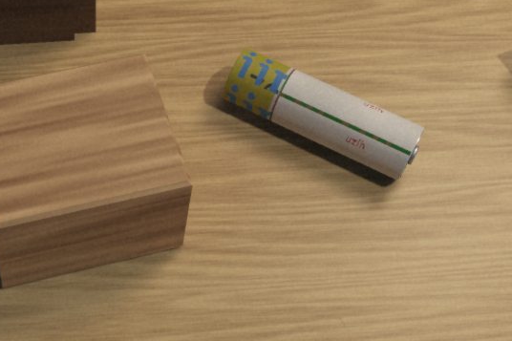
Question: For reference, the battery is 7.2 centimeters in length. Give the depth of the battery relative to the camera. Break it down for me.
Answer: Real size ≈ 7.2 cm (from the question)
Edges: (231, 70), (414, 155)
Size in pixels = √((414 − 231)² + (155 − 70)²) = 202 px
Focal length ≈ 1040 px
Distance = focal length × real size ÷ size in pixels = 1040 × 7.2 ÷ 202 = 37.1 cm
